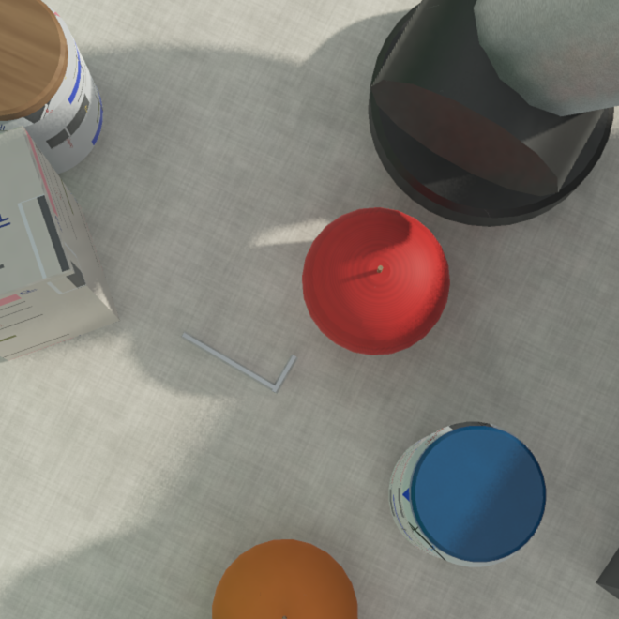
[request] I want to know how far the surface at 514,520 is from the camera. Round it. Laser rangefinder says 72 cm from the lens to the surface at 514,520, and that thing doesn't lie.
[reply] 72 cm
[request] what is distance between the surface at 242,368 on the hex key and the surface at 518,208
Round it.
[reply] 18 cm
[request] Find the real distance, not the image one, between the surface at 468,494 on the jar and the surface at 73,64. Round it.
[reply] 30 cm
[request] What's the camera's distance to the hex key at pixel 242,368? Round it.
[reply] 86 cm
